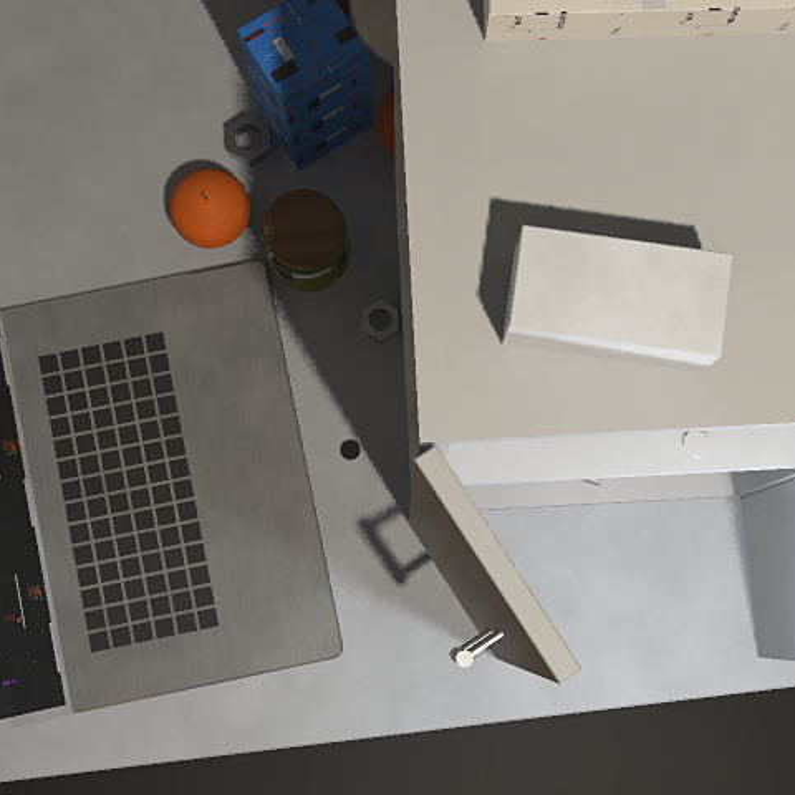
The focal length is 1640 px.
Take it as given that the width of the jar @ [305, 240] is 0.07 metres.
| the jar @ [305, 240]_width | 0.07 metres |
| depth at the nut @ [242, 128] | 1.46 metres |
